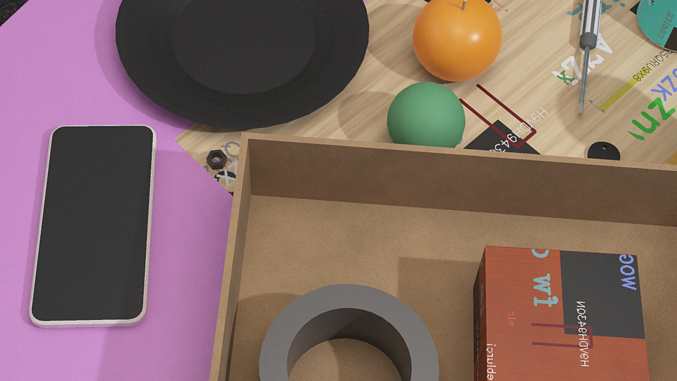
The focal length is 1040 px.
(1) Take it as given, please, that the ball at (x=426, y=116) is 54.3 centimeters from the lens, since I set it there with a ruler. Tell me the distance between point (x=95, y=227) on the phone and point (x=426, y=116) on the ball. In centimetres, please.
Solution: 18.1 centimeters
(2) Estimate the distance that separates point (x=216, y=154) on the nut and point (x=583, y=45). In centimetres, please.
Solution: 22.6 centimeters
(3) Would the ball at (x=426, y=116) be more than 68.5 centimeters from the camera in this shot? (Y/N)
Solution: N
